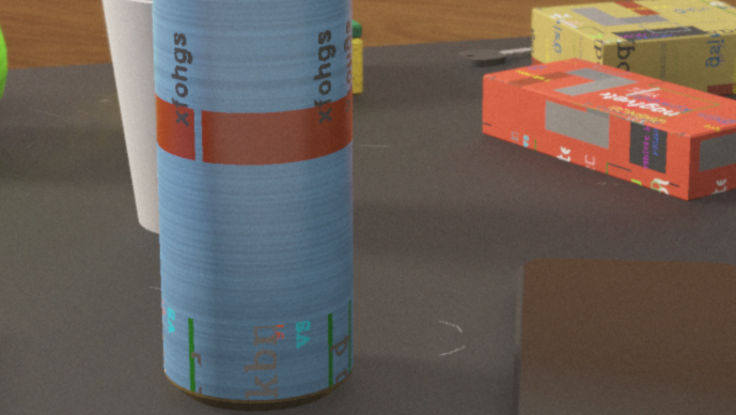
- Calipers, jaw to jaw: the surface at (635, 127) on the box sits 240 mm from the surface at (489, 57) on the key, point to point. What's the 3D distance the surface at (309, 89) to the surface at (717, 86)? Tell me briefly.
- 475 mm
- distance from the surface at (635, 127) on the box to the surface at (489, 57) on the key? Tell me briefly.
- From what you told me, 240 mm.
